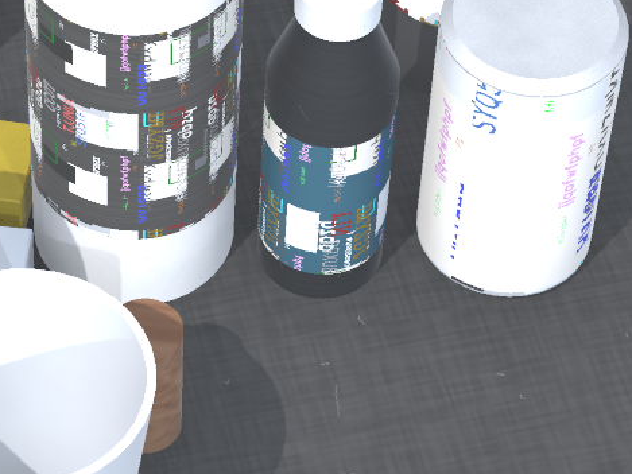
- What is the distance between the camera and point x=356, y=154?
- 1061 millimeters.
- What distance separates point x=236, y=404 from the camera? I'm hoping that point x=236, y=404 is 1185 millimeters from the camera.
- 1093 millimeters.
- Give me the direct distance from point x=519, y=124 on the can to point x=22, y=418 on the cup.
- 199 millimeters.
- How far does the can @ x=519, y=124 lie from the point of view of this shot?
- 1047 millimeters.
